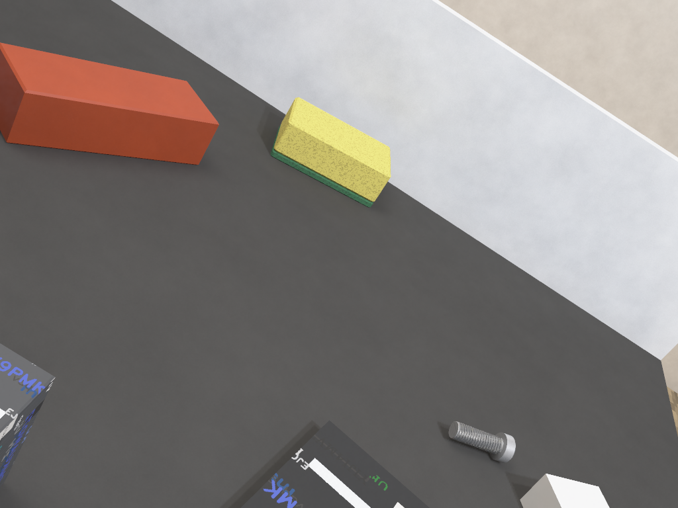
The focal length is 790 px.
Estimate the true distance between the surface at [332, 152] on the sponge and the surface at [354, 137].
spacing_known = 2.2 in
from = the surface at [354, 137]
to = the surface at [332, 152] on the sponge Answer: 2.2 in.
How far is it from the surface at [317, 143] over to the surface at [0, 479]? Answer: 21.4 in.
